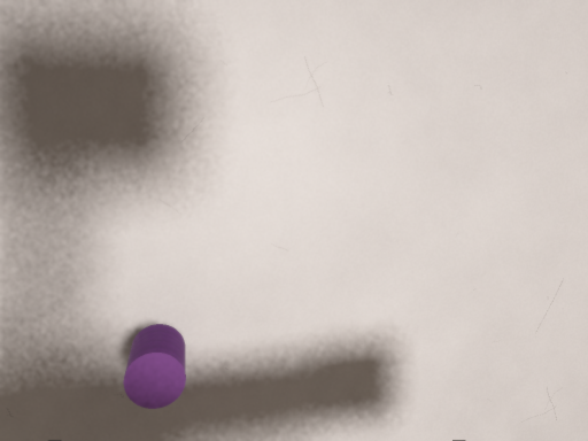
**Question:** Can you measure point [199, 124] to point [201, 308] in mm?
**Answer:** ~57 mm

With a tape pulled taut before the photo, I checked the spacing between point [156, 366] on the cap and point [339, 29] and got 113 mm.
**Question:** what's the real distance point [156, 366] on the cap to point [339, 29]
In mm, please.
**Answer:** 113 mm

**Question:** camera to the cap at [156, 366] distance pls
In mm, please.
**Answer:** ~135 mm

